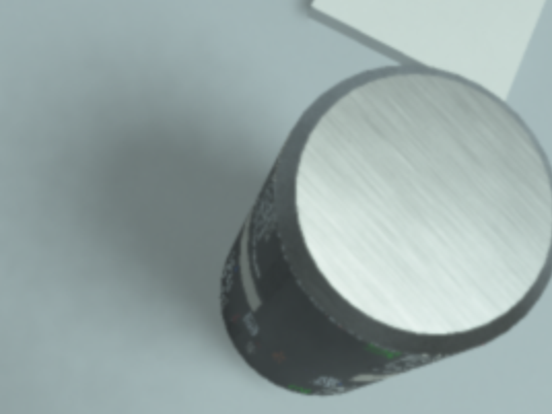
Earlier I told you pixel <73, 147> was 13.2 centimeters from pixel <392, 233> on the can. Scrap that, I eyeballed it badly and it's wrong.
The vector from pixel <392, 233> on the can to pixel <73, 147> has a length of 15.3 centimeters.
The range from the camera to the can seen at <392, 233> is 19.7 centimeters.
